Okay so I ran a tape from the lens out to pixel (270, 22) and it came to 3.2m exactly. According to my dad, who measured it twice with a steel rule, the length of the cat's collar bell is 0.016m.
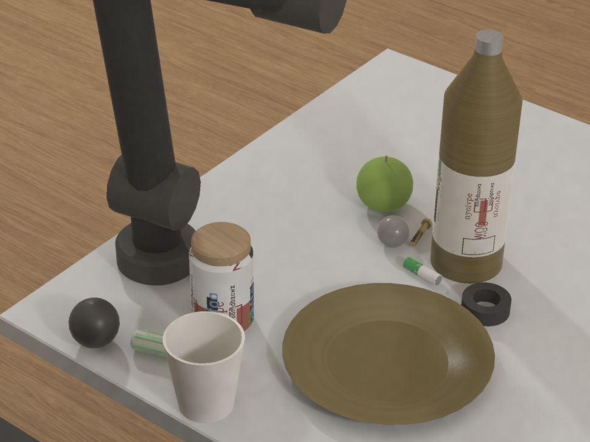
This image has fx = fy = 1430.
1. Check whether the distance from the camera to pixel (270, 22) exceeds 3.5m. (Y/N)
N
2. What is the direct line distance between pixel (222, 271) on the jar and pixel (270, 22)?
It comes to 1.9m.
